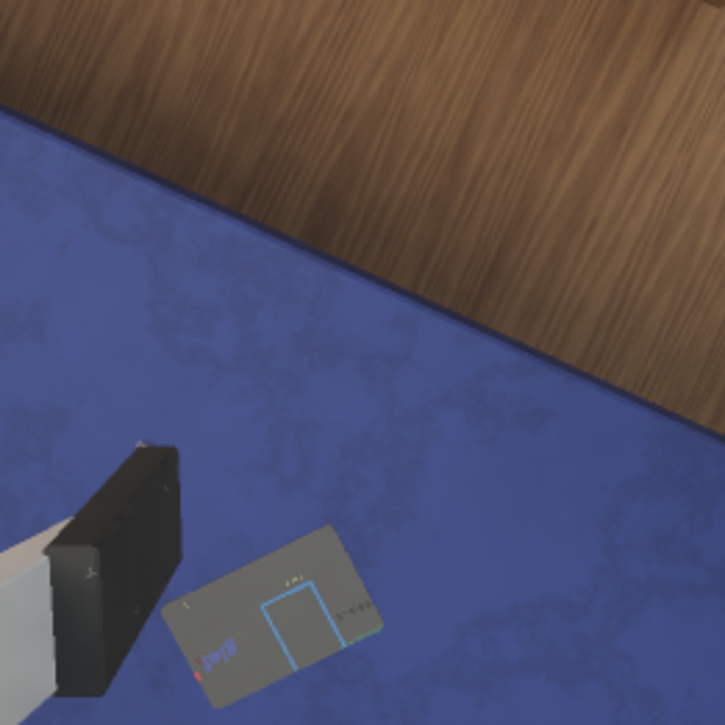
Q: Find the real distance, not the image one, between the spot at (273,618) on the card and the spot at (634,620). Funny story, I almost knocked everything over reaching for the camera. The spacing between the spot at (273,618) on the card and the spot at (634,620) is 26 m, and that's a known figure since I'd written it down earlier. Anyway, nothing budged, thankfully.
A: Roughly 0.162 m. The 26 m figure must have the wrong number or unit.
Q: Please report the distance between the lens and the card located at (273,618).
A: approximately 0.428 m
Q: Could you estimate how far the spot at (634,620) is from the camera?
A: approximately 0.422 m
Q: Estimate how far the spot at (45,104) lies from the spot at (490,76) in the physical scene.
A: approximately 0.5 m
